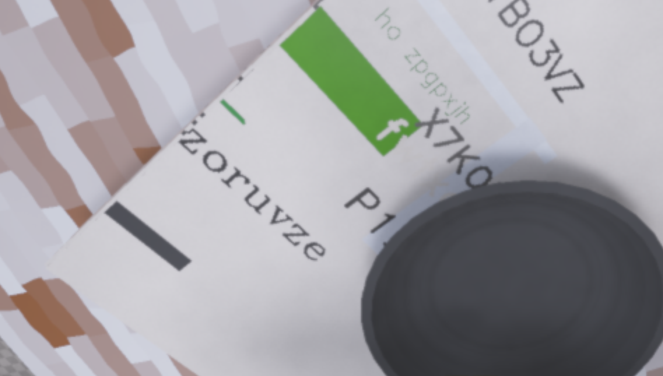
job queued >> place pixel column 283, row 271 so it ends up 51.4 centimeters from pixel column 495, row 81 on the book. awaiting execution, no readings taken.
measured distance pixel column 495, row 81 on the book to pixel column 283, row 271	8.3 centimeters
